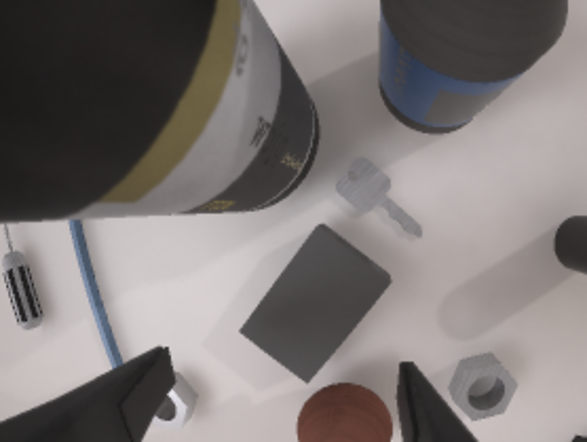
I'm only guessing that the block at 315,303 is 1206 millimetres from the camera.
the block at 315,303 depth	143 millimetres.
